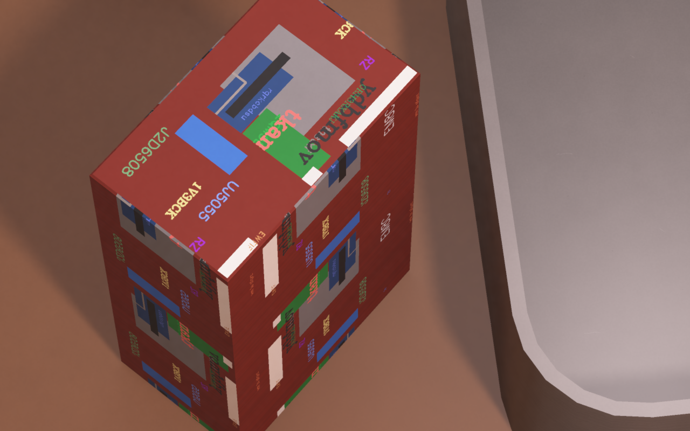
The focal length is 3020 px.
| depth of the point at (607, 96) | 1163 mm |
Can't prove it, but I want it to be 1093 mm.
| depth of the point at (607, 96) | 1163 mm |
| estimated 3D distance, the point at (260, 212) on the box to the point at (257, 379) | 107 mm |
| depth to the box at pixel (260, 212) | 967 mm |
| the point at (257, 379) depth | 1057 mm |
